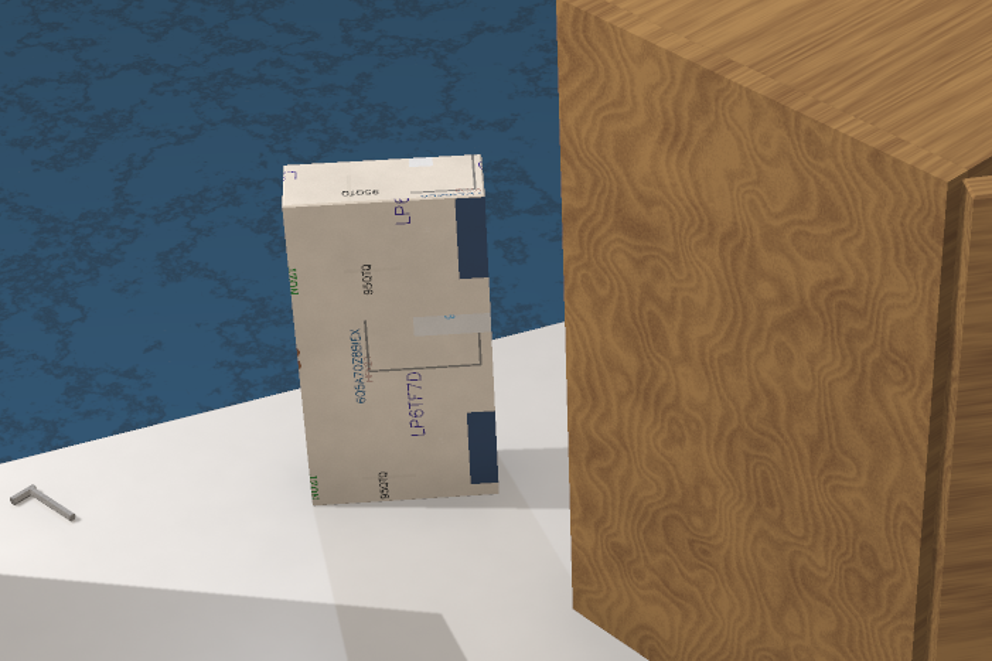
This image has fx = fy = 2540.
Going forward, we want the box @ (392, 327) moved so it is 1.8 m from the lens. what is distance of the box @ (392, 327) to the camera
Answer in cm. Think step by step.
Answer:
Actual span ≈ 9.4 cm
Edges: (296, 335), (490, 324)
Span in pixels = sqrt((490 - 296)^2 + (335 - 324)^2) = 194 px
Depth = focal length * actual span / span in pixels = 2540 * 9.4 / 194 = 123.1 cm
